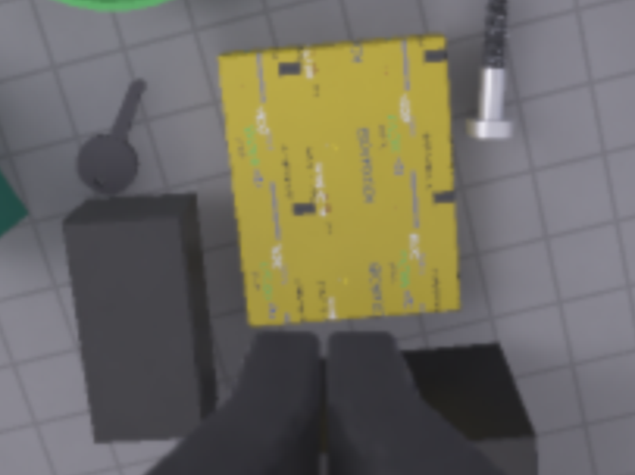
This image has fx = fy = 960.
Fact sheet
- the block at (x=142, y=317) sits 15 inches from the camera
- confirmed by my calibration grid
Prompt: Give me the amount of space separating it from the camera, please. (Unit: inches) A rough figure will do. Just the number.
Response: 15

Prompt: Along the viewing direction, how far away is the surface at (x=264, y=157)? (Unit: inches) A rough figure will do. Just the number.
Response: 15

